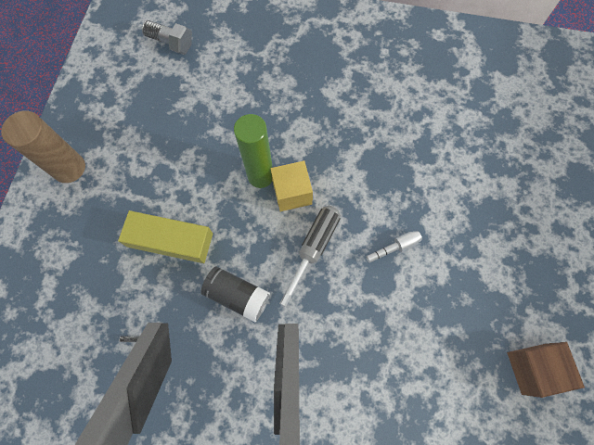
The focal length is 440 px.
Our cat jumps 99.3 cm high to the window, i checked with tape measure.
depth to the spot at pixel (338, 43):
44.9 cm
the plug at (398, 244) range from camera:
37.4 cm
